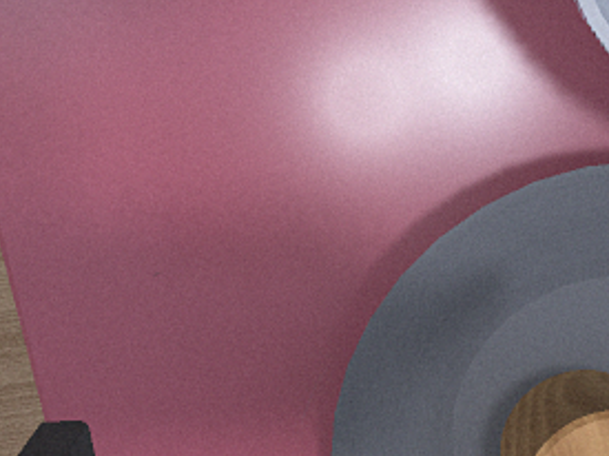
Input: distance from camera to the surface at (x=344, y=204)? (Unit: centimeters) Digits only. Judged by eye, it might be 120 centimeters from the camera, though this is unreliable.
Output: 21.4
